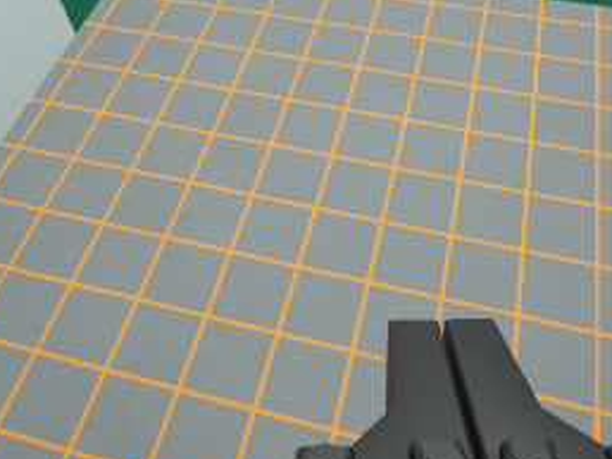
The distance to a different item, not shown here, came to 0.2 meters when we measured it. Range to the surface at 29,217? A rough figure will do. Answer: about 0.29 meters
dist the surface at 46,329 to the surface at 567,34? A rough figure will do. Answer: about 0.31 meters
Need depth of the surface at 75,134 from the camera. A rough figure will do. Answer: about 0.32 meters
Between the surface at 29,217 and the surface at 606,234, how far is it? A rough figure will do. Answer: about 0.27 meters
